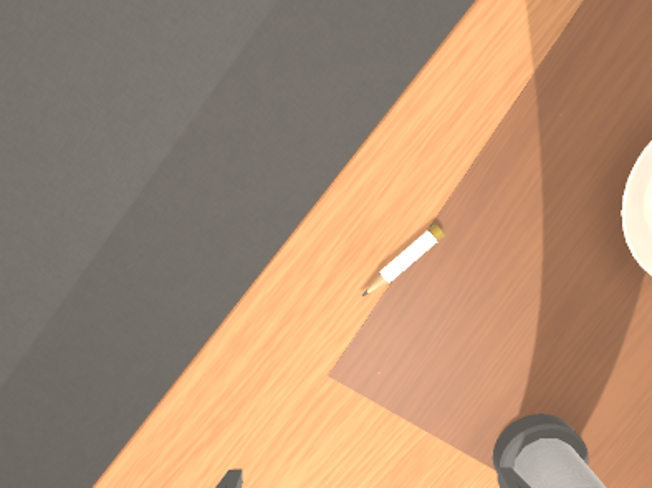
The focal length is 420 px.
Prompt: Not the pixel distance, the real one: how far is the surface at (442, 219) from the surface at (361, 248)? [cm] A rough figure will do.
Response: approx. 8 centimeters

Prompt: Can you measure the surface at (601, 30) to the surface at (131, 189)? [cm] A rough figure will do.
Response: approx. 106 centimeters

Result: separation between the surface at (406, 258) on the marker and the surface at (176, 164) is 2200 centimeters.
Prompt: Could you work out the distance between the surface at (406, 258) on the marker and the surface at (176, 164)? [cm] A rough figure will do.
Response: Roughly 89 centimeters. The 2200 centimeters figure must have the wrong number or unit.

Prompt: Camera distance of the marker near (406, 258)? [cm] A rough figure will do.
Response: approx. 37 centimeters

